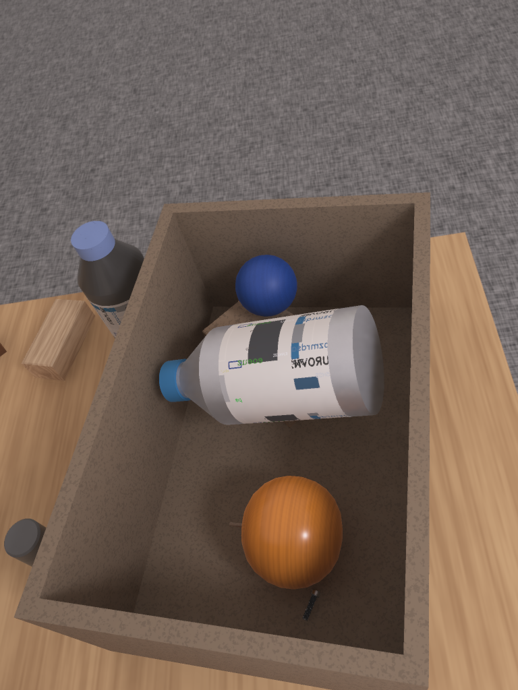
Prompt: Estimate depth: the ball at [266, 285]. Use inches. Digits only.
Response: 16.5

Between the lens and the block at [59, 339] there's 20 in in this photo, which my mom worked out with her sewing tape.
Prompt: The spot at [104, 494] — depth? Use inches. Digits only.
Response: 13.6

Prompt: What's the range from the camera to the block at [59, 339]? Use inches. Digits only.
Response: 20

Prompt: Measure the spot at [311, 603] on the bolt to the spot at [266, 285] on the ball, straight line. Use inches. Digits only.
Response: 8.3

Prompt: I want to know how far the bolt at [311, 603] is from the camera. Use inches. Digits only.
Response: 14.2

